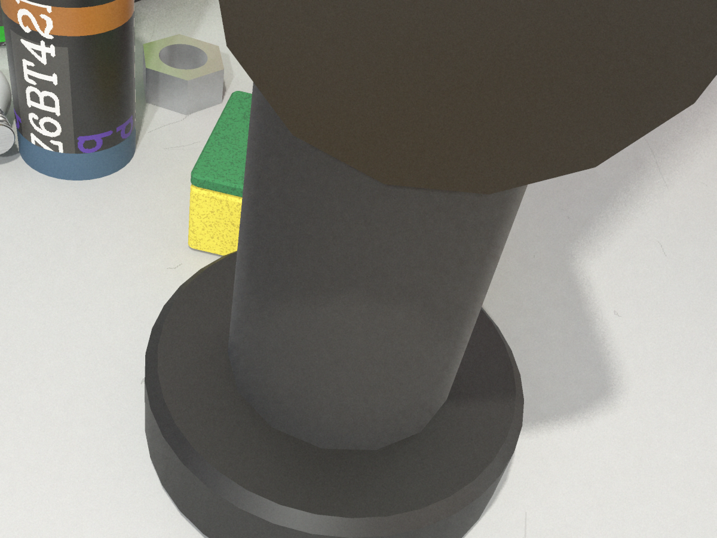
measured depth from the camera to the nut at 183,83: 429 millimetres
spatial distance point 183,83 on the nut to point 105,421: 192 millimetres
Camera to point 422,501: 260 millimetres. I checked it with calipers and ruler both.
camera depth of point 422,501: 260 millimetres
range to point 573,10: 153 millimetres
